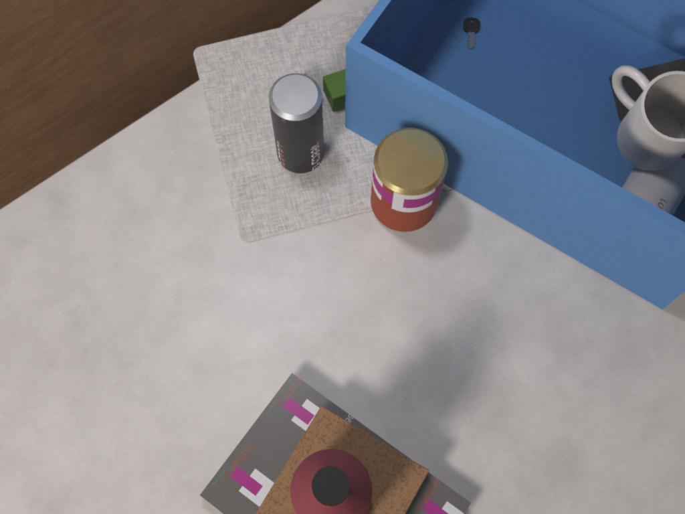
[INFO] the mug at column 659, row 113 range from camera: 95.3 cm.
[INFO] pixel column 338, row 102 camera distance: 102 cm.
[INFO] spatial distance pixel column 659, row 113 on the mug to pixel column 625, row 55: 13.6 cm.
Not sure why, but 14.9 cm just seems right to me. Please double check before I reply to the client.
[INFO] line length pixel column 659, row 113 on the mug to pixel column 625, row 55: 13.6 cm.
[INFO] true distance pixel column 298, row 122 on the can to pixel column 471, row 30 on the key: 29.4 cm.
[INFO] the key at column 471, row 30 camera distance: 106.5 cm.
